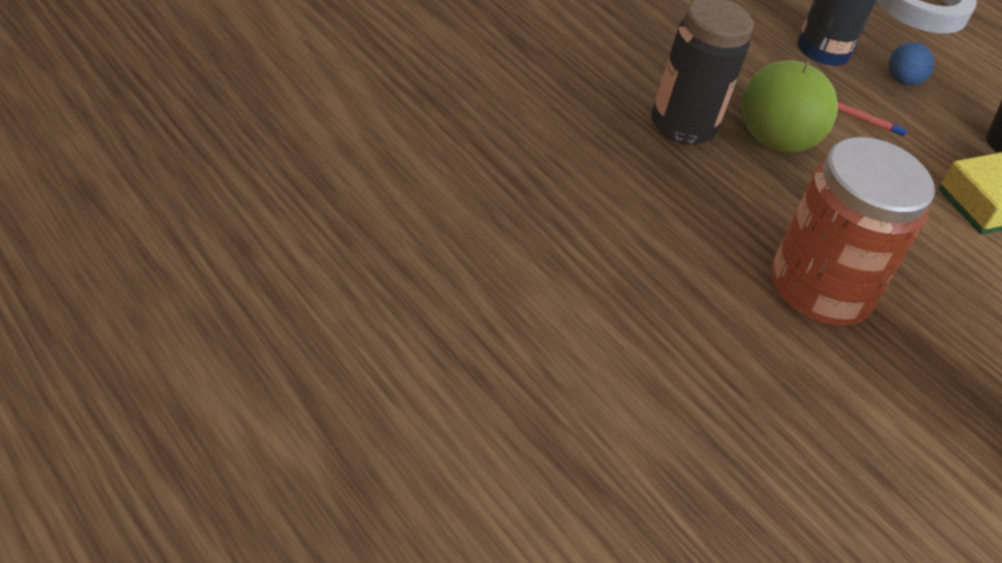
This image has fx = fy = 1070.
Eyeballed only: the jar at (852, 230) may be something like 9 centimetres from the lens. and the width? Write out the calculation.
Depth: about 75.9 cm
Endpoints: (799, 205), (904, 257)
Size in the image = sqrt((904 - 799)^2 + (257 - 205)^2) = 117 px
Real size = depth * size in the image / focal length = 75.9 * 117 / 1070 = 8.3 cm
